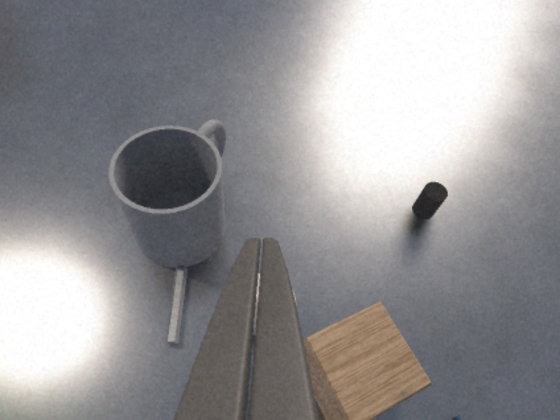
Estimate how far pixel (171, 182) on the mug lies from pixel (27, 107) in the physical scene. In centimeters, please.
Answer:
17.4 centimeters
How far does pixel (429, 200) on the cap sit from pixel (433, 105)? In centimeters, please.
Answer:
14.9 centimeters
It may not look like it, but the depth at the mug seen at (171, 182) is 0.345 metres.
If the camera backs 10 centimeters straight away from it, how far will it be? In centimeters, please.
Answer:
44.5 centimeters
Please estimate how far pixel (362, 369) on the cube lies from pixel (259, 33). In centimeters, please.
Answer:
38.9 centimeters
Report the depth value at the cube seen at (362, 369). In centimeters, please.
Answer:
24.4 centimeters
